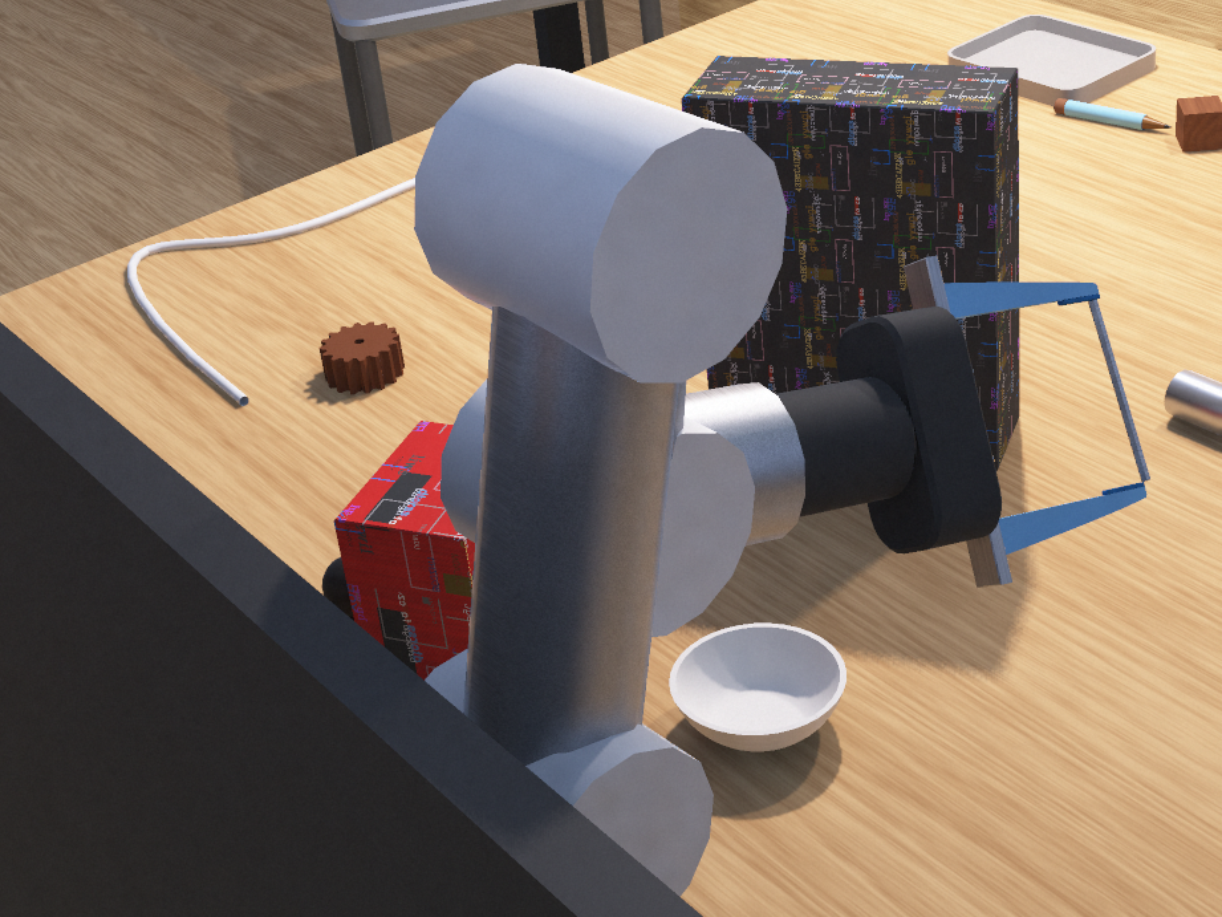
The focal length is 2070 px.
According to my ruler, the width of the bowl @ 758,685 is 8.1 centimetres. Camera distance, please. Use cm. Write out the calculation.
Real span ≈ 8.1 cm (from the question)
Opposite edges: (670, 687), (844, 687)
Span in pixels = 844 - 670 = 174 px
Depth = focal length * real span / span in pixels = 2070 * 8.1 / 174 = 96.4 cm
